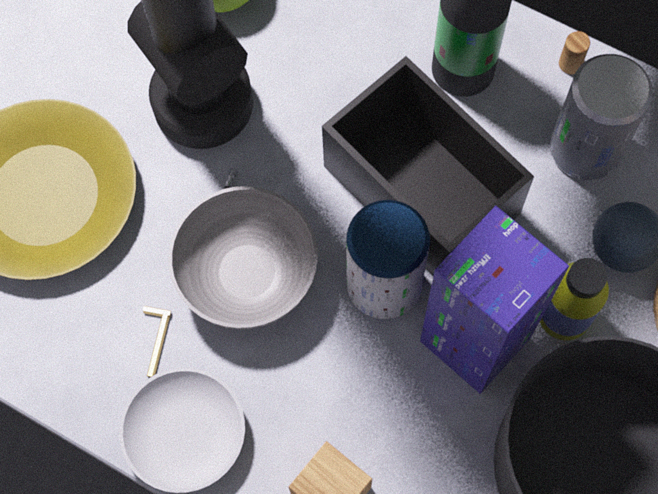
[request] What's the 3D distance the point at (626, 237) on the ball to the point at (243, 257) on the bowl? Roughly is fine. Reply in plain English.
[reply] Roughly 13 inches in a straight line.
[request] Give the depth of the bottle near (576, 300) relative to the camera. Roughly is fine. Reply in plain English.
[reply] Looks like 37 inches.
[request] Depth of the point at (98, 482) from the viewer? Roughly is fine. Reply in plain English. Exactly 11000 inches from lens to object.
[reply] About 72 inches, going by the photo. Is 11000 inches a typo?
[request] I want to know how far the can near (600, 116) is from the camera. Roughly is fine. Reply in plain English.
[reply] Its depth is about 38 inches.
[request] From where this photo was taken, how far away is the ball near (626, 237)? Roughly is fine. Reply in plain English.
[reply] 39 inches or so.
